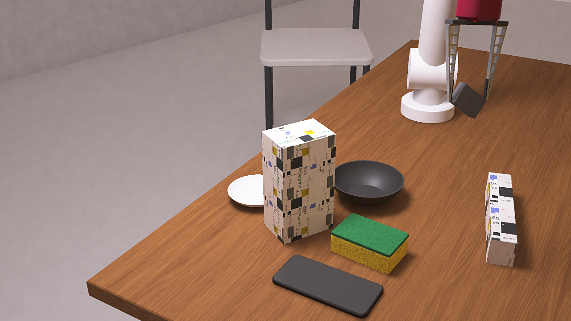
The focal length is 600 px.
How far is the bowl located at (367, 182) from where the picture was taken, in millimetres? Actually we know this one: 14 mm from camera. That 14 mm doesn't fit this picture. I'd estimate 1101 mm.
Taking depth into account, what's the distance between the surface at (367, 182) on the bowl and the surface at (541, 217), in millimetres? 300 mm
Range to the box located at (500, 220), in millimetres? 927 mm
